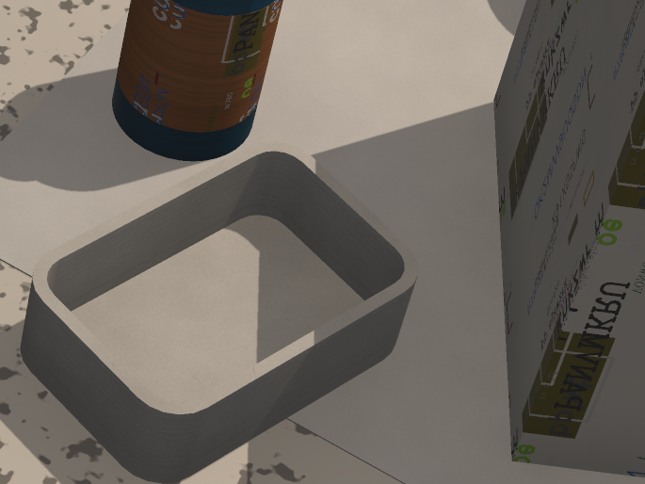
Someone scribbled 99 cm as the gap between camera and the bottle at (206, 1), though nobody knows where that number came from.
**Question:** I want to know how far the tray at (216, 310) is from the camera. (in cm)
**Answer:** 98.4 cm

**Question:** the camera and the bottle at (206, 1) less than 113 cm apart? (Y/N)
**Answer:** Y

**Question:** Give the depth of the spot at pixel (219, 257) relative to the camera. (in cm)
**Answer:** 100 cm

